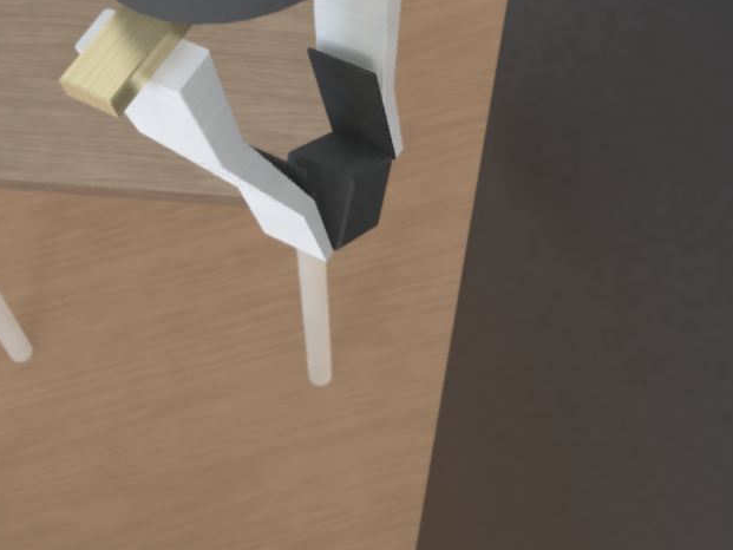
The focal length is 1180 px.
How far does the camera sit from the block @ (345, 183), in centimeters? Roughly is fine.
34 centimetres.

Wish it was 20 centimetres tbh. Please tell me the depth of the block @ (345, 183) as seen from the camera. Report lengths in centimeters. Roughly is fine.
34 centimetres.

